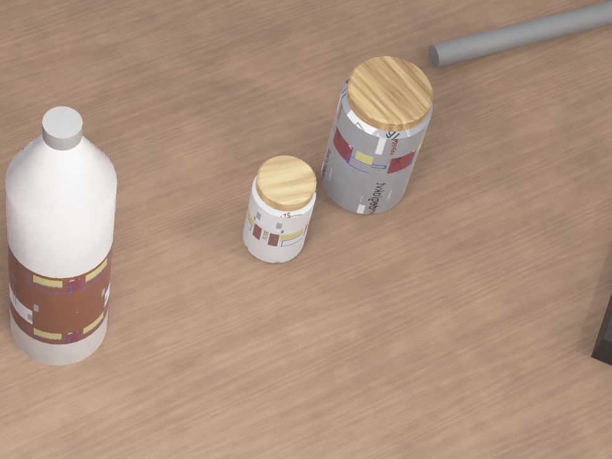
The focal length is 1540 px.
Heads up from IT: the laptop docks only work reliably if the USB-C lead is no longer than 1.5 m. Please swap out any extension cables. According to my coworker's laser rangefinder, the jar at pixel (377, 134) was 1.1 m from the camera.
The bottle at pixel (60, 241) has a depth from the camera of 0.9 m.
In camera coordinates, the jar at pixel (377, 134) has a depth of 1.1 m.
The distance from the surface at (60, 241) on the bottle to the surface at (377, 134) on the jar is 0.3 m.
